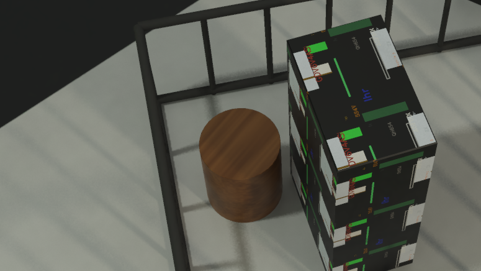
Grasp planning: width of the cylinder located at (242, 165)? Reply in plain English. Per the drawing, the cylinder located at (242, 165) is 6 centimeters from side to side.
The cylinder located at (242, 165) has a width of 6 centimeters.
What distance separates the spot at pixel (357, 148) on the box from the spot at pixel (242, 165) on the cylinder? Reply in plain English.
A string stretched from the spot at pixel (357, 148) on the box to the spot at pixel (242, 165) on the cylinder would measure 15 centimeters.
